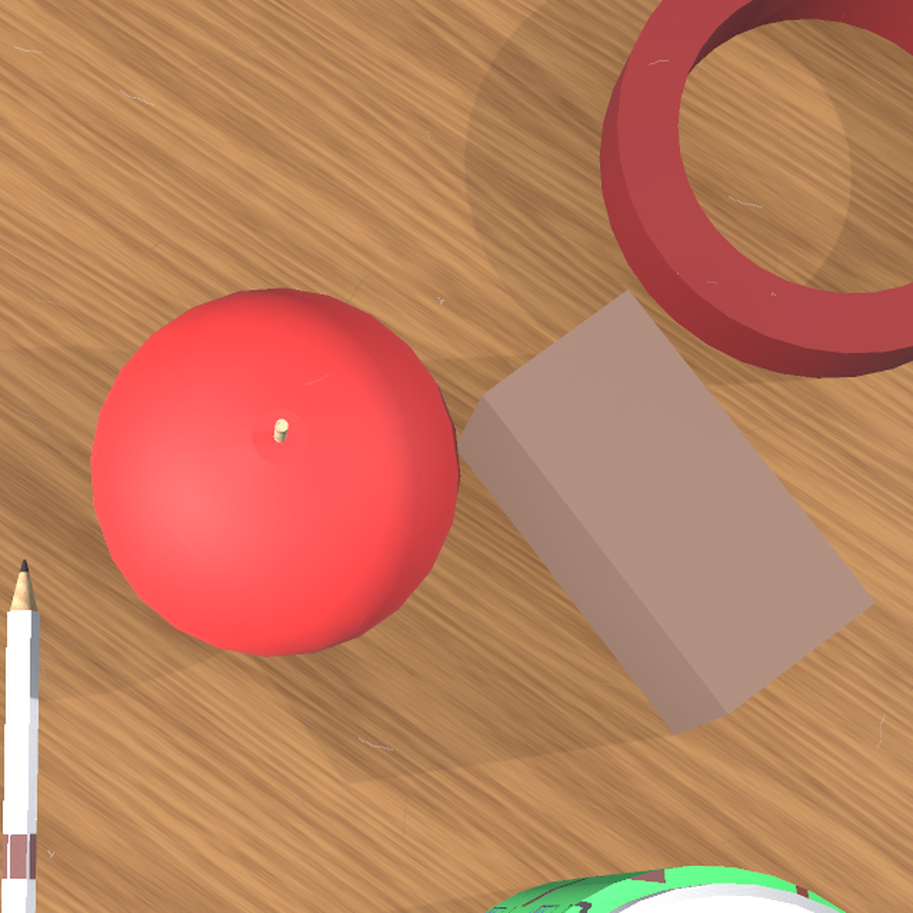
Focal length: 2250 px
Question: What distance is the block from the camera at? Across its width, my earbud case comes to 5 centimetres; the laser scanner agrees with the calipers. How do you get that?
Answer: Actual span ≈ 8.2 cm
Opposite edges: (536, 356), (779, 674)
Span in the image = √((779 − 536)² + (674 − 356)²) = 400 px
Distance = focal length × actual span ÷ span in the image = 2250 × 8.2 ÷ 400 = 46.1 cm
